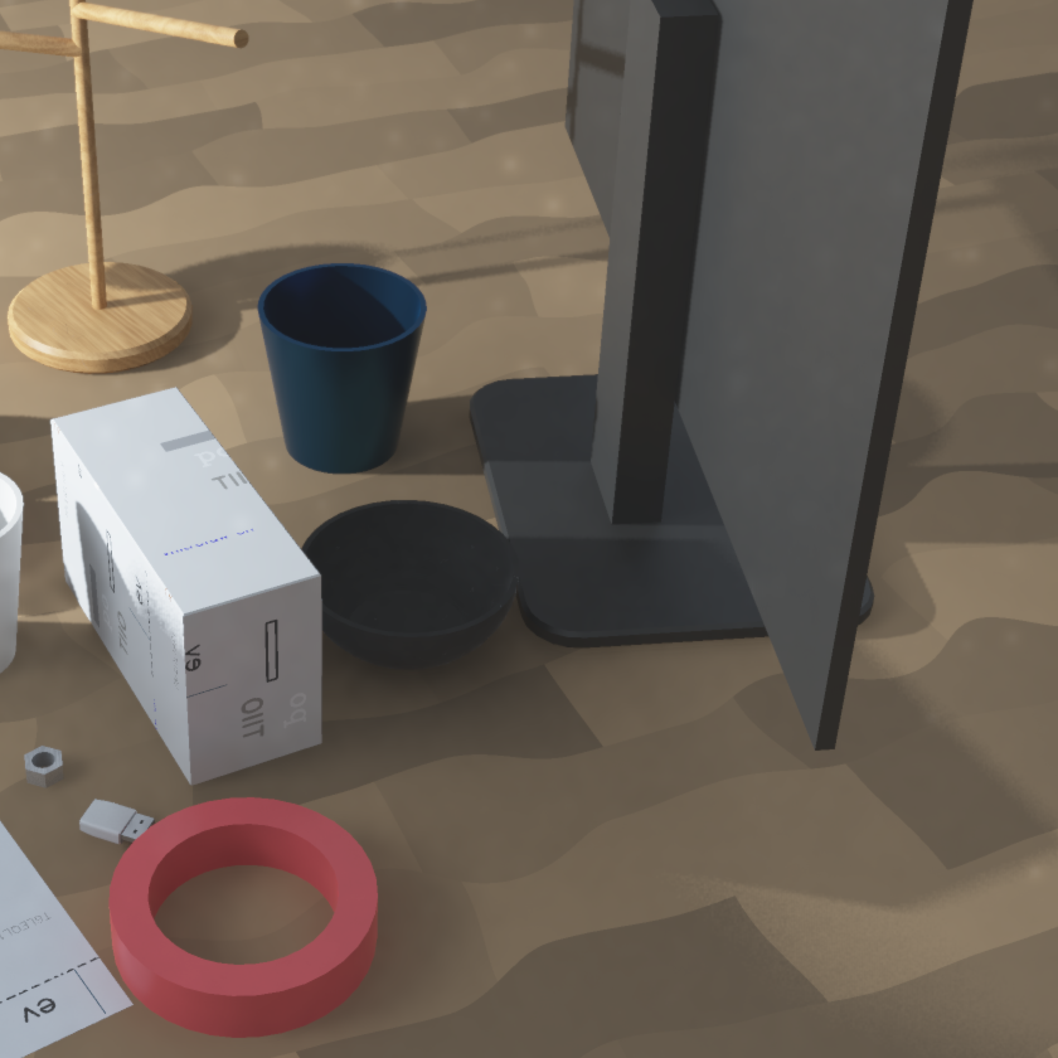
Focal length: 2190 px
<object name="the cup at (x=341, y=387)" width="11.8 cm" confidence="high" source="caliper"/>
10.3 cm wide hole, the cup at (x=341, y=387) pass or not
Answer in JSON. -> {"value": false}
